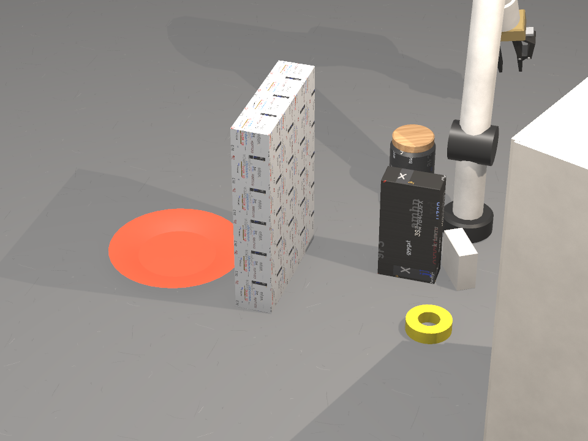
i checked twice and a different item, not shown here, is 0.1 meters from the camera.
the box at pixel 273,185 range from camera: 2.09 meters
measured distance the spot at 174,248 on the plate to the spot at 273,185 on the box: 0.3 meters
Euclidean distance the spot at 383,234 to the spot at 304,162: 0.16 meters
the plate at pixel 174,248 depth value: 2.33 meters
